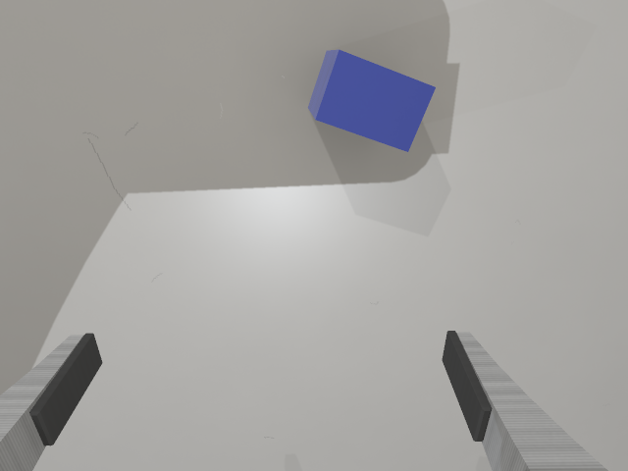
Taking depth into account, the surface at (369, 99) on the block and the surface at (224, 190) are 8.3 cm apart.
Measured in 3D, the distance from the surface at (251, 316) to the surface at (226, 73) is 12.2 cm.
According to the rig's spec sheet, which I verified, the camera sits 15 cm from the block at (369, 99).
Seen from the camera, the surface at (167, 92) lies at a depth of 17.9 cm.
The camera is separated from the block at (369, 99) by 15 cm.
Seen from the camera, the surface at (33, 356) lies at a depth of 22.4 cm.
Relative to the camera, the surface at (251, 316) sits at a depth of 22.6 cm.
